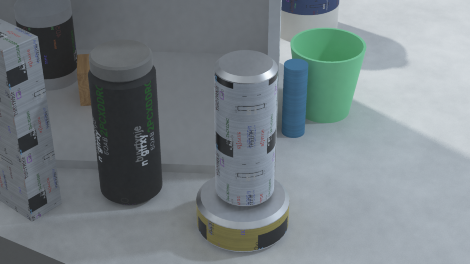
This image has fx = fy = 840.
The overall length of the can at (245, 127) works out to 13.9 centimeters.
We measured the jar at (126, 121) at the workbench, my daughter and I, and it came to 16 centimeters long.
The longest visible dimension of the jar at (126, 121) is 16 centimeters.
